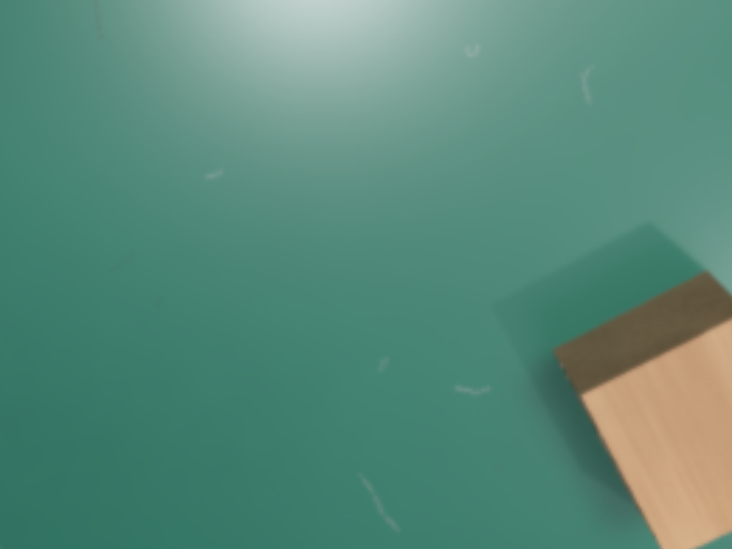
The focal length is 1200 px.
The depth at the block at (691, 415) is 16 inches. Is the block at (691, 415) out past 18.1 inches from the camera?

No

